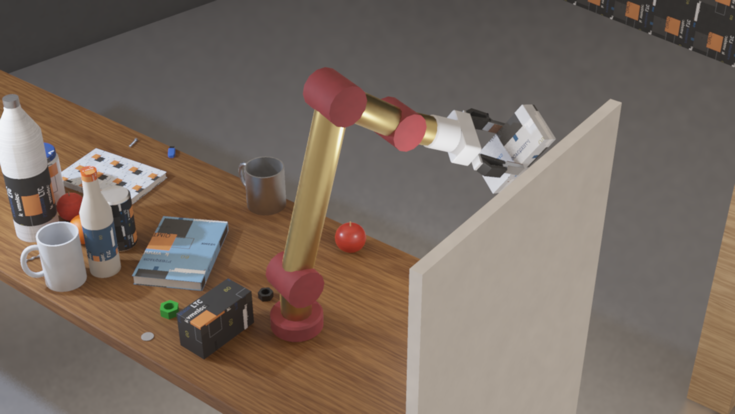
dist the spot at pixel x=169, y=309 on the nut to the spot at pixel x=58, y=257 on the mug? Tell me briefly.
0.23 m
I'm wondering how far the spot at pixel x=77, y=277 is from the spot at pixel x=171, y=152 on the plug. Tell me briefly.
The distance is about 0.49 m.
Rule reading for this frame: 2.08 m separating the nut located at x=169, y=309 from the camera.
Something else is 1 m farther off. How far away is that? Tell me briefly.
Going by the figure you gave, it's 3.08 m.
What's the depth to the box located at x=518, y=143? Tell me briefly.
The camera is 2.13 m from the box located at x=518, y=143.
